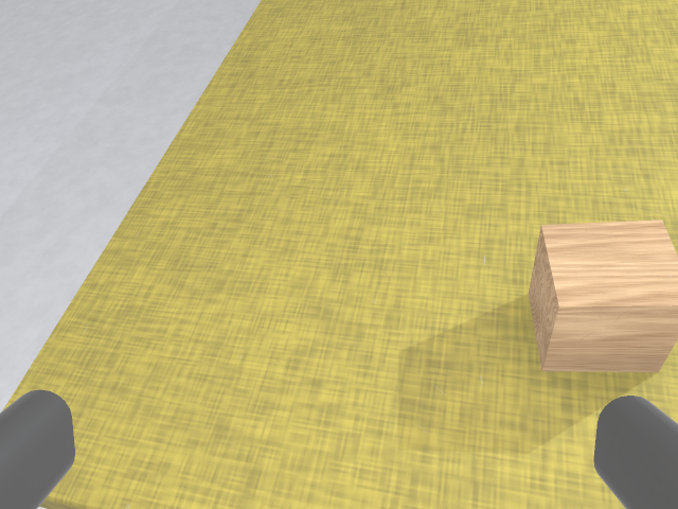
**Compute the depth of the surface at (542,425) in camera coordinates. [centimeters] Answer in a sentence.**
Seen from the camera, the surface at (542,425) lies at a depth of 28.8 cm.

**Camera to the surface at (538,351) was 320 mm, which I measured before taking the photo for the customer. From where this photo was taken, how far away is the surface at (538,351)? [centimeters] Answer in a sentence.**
The z-distance from the camera to the surface at (538,351) is 32 cm.

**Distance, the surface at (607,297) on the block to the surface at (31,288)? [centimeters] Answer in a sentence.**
The surface at (607,297) on the block and the surface at (31,288) are 156.5 cm apart.

